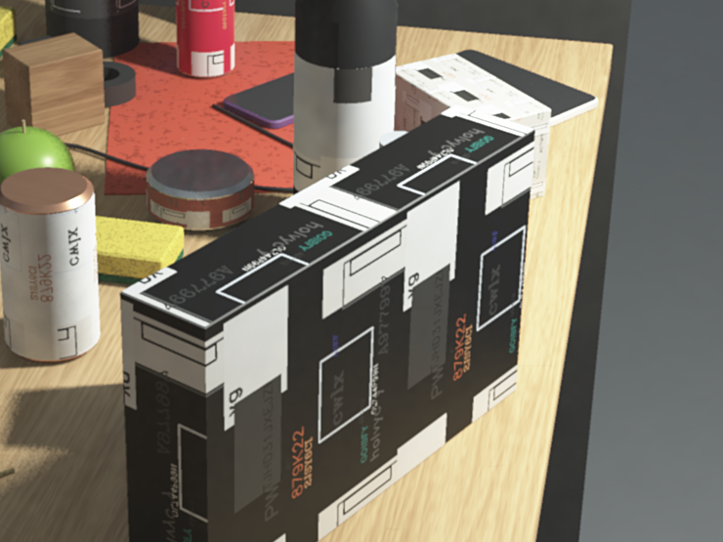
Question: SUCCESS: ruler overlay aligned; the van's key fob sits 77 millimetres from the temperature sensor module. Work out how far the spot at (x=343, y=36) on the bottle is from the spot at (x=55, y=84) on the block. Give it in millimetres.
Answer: ~335 mm

